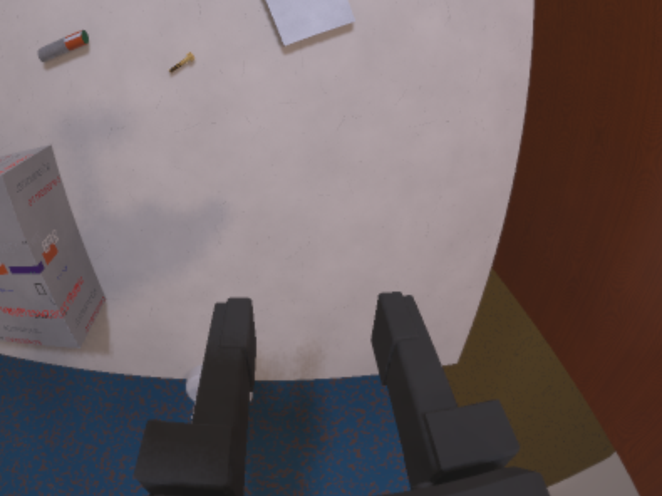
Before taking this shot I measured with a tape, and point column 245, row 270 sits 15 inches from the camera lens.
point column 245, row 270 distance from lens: 15 inches
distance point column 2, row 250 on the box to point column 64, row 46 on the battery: 7.6 inches
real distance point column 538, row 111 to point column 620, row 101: 7.4 inches
